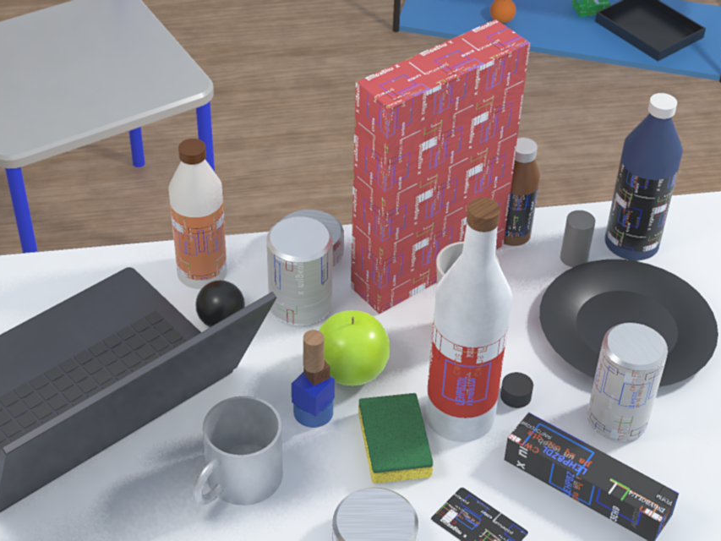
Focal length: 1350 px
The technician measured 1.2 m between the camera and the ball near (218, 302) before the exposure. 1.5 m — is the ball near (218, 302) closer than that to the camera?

Yes.

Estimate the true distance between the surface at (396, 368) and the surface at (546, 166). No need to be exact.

Around 1.3 m.

